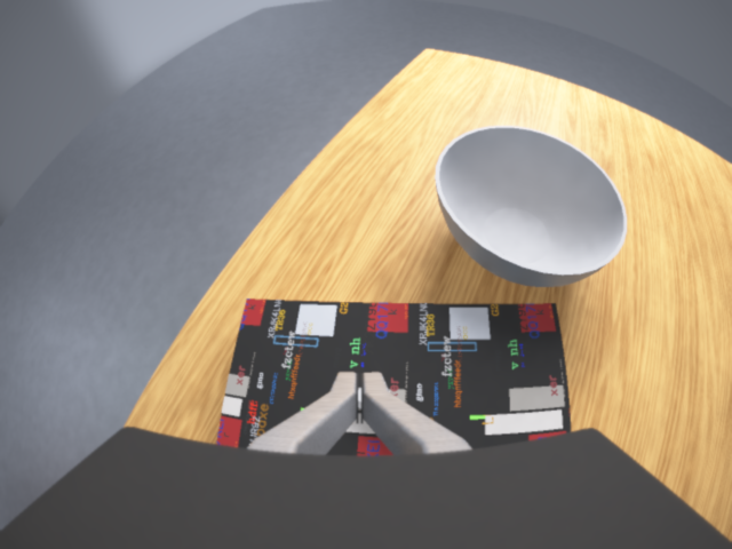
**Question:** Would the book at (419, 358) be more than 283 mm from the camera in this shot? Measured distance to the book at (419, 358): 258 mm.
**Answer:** no

